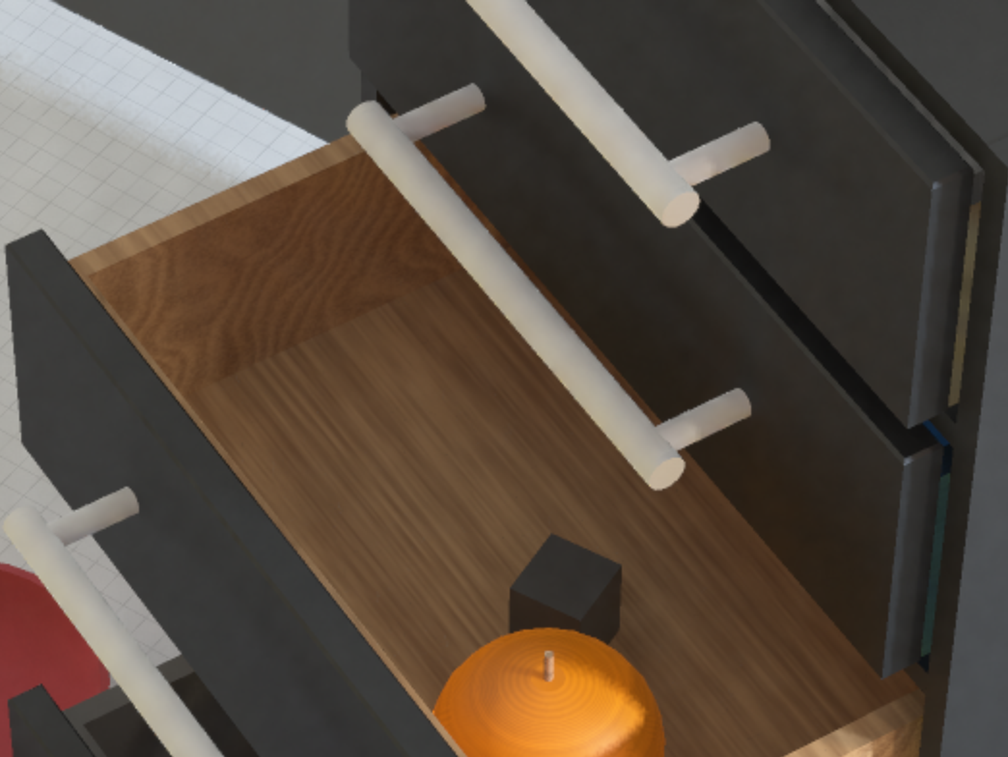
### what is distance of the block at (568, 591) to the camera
1.56 m

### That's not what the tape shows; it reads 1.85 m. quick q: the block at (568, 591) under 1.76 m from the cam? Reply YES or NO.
NO

